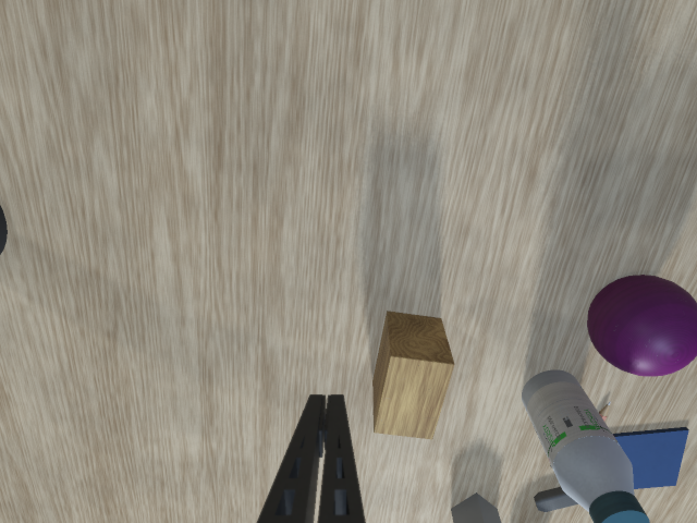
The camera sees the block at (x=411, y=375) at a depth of 292 mm.
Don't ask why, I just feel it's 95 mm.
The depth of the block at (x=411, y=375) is 292 mm.
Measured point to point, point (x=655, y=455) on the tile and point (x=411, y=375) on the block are 272 mm apart.
